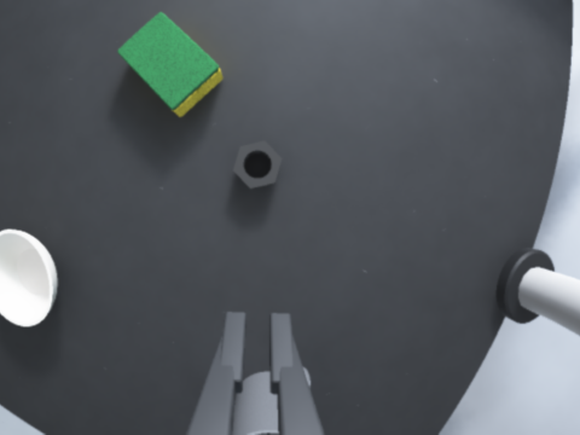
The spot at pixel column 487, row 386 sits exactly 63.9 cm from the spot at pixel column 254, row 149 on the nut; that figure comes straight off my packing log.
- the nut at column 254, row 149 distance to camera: 33.3 cm
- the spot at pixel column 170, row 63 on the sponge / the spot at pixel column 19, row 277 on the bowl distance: 32.4 cm
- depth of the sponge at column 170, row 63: 30.6 cm
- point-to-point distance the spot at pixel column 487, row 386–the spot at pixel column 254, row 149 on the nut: 63.9 cm
